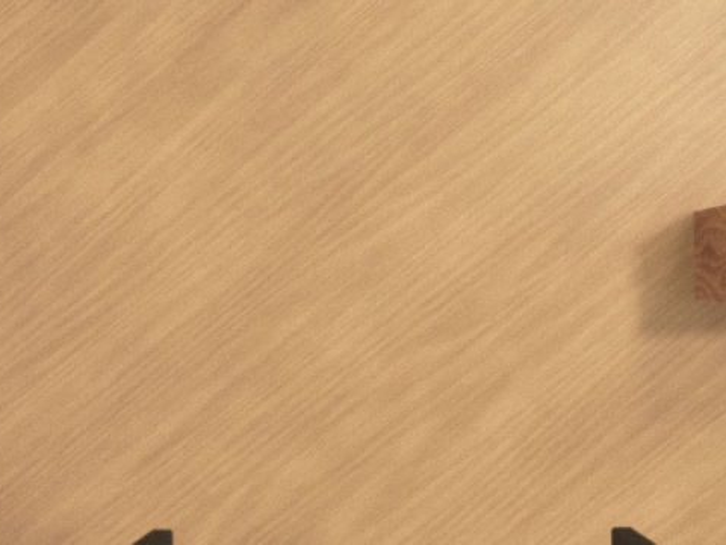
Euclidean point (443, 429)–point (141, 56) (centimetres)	18
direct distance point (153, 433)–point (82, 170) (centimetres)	10
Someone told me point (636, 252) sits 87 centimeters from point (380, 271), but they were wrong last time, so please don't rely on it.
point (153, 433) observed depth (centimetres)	23
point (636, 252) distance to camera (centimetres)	22
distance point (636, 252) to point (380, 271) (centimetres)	9
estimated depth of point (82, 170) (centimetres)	23
